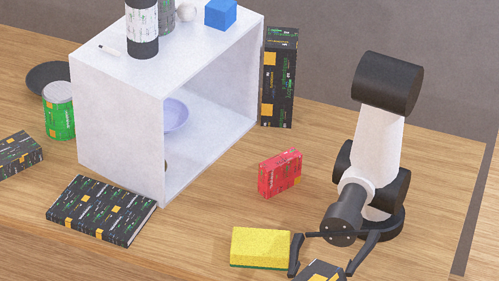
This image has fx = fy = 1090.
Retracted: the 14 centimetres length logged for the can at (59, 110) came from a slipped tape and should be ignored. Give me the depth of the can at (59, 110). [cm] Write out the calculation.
Real size ≈ 12.6 cm
Edges: (55, 81), (61, 140)
Apparent size = √((61 − 55)² + (140 − 81)²) = 59 px
Distance from the camera = focal length × real size / apparent size = 1090 × 12.6 / 59 = 232.8 cm
